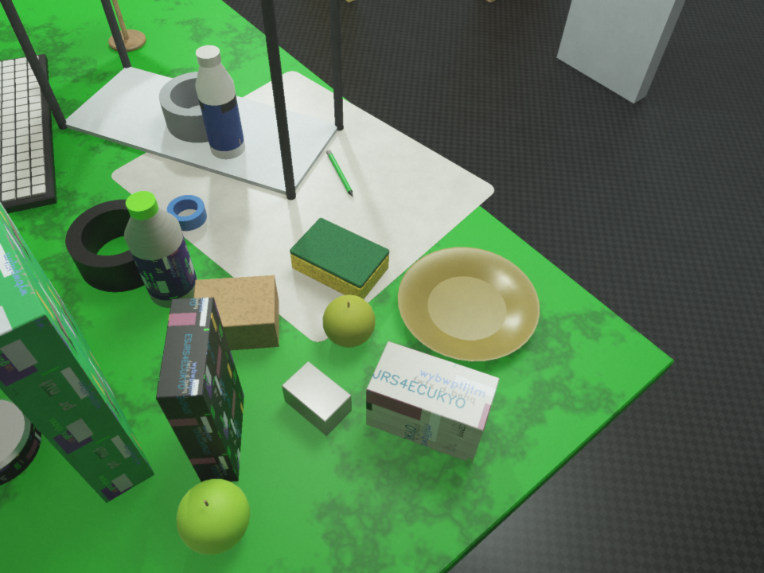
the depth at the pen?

90.1 cm

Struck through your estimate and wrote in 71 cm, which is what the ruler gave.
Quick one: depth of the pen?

71 cm

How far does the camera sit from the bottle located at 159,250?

53.7 cm

